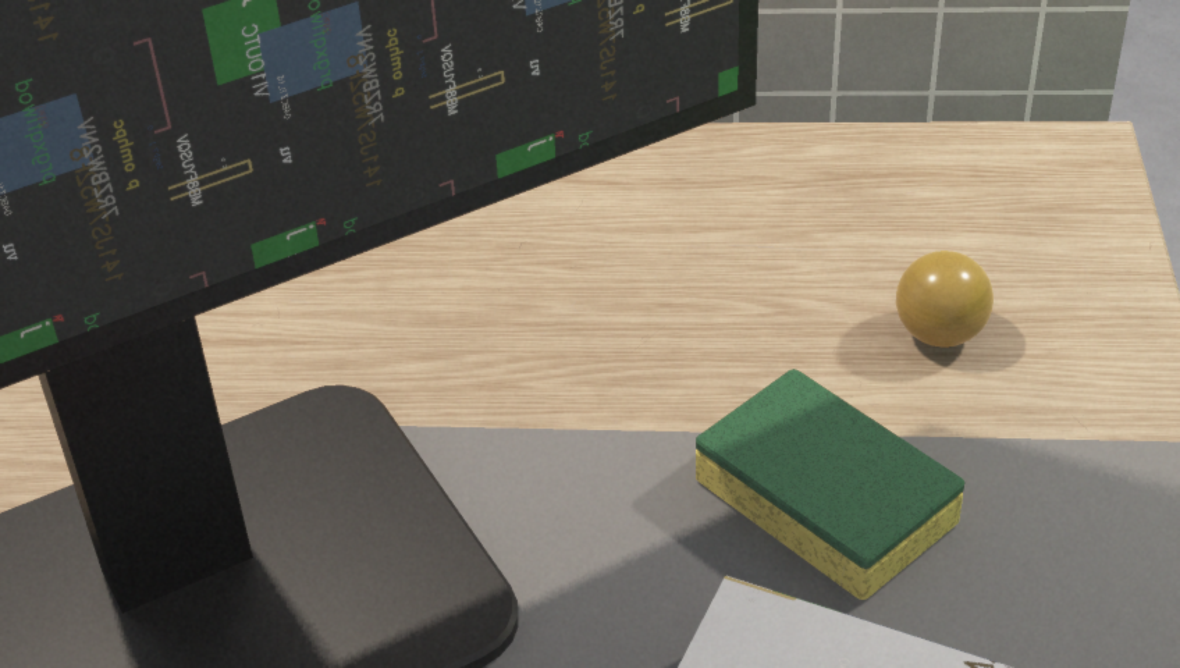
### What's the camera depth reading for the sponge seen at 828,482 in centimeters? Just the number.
75.5

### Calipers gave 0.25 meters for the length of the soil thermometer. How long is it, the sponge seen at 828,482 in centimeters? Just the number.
9.7

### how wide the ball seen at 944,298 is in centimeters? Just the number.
4.1

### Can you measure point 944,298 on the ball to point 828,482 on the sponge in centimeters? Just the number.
11.5

